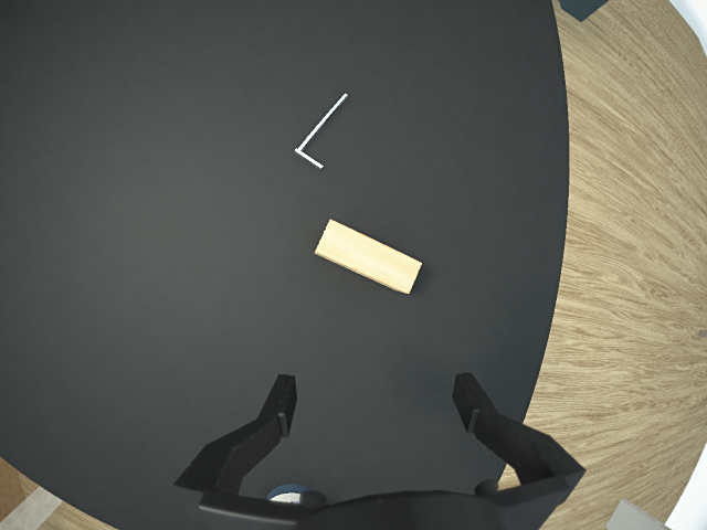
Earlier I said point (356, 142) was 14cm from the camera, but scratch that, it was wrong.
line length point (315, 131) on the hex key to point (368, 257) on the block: 12cm
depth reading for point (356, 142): 26cm
